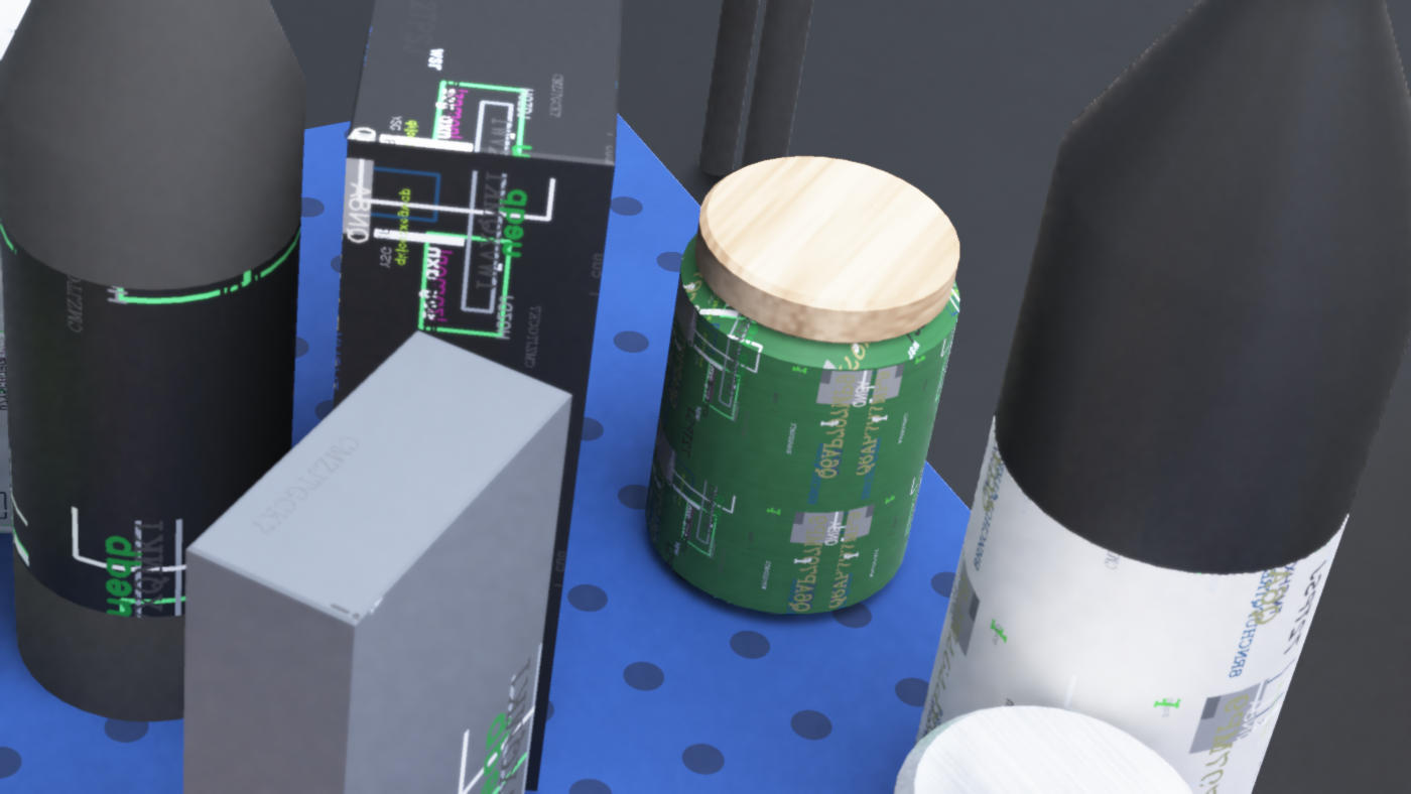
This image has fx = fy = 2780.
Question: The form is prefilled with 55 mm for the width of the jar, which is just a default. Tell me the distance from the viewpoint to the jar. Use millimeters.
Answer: About 782 mm.

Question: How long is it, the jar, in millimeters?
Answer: About 136 mm.

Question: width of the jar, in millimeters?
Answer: About 80 mm.

